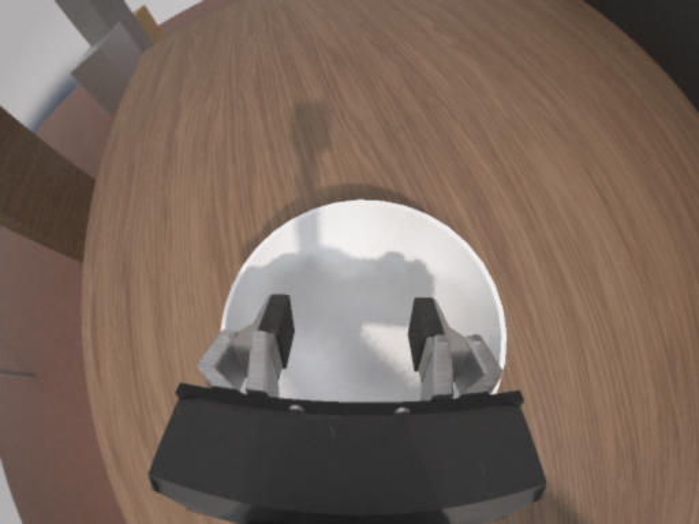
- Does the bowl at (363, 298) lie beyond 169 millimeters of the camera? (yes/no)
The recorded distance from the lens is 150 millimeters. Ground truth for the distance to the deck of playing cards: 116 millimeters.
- no
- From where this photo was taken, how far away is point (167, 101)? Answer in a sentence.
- That's 247 millimeters.
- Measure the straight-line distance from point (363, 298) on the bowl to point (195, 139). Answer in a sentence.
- I get 200 millimeters.
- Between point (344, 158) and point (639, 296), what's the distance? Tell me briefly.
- Straight line: 229 millimeters.
